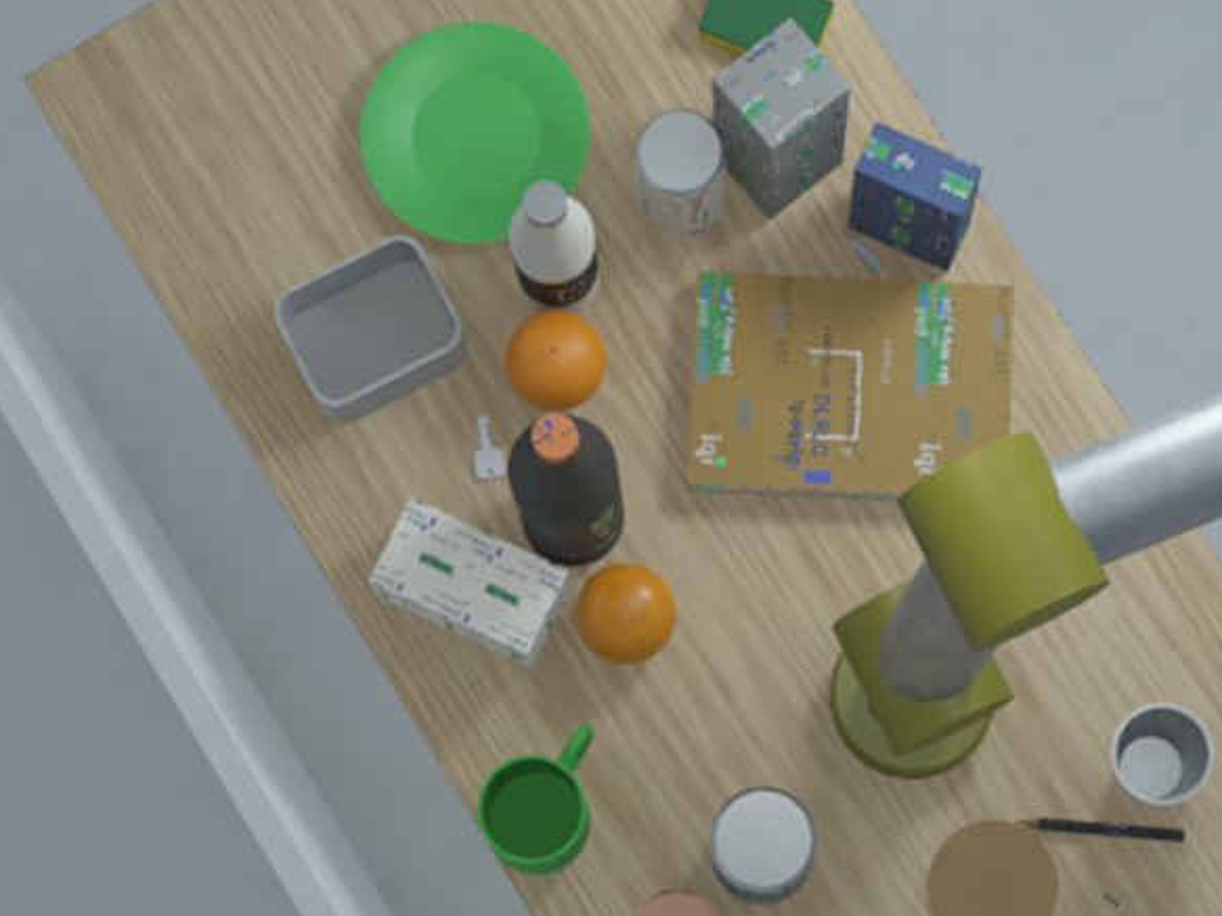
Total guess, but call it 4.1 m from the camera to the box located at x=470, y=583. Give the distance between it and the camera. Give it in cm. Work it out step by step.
True span ≈ 7.2 cm
Opposite edges: (449, 629), (491, 538)
Span in the image = √((491 - 449)² + (629 - 538)²) = 100 px
Focal length ≈ 4050 px
Distance from the camera = focal length · true span / span in the image = 4050 · 7.2 / 100 = 291.6 cm
